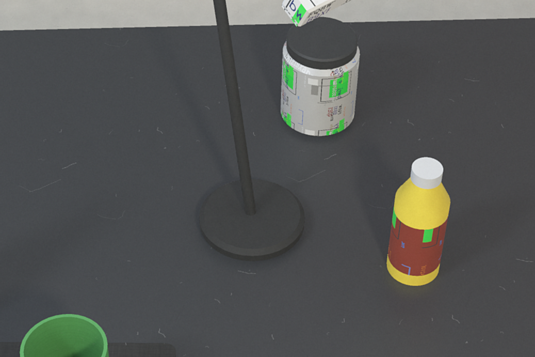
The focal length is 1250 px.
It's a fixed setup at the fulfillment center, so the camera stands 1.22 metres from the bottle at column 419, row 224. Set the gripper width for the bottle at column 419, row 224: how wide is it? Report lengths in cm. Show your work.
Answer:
Distance from the camera ≈ 122.0 cm (from the question)
Endpoints: (392, 217), (445, 225)
Apparent size = √((445 - 392)² + (225 - 217)²) = 54 px
Physical size = distance from the camera · apparent size / focal length = 122.0 · 54 / 1250 = 5.3 cm
